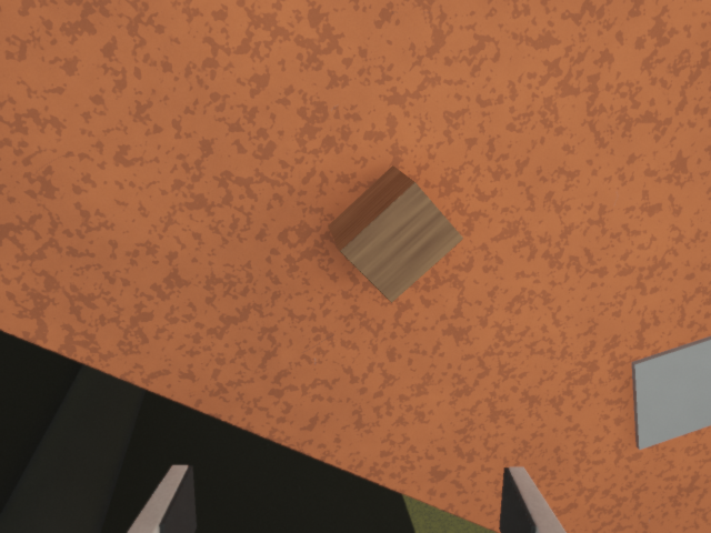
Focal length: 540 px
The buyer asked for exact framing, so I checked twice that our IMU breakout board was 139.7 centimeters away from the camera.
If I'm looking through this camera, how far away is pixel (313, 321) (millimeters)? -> ~291 millimeters.
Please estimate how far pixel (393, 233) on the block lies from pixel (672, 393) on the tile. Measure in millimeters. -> ~242 millimeters.
